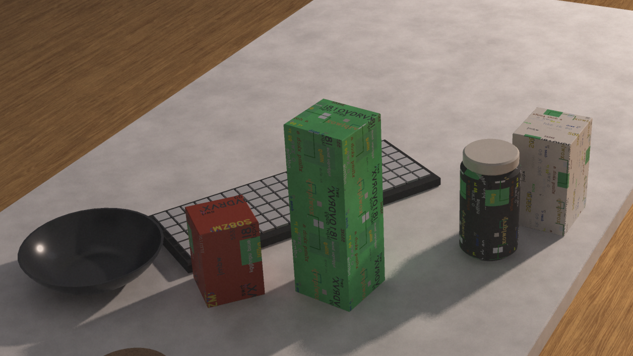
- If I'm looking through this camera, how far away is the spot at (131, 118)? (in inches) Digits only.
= 123.3
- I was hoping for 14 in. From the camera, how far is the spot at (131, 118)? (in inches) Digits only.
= 123.3
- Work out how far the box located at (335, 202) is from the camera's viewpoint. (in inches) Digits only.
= 47.1
